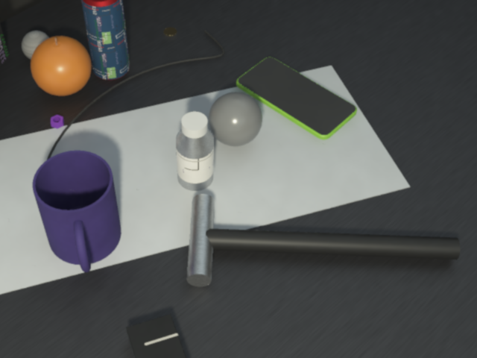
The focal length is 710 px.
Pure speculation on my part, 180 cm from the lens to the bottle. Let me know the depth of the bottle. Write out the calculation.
Actual size ≈ 4.4 cm
Endpoints: (176, 151), (213, 151)
Size in pixels = 213 - 176 = 37 px
Distance = focal length · actual size / size in pixels = 710 · 4.4 / 37 = 84.4 cm
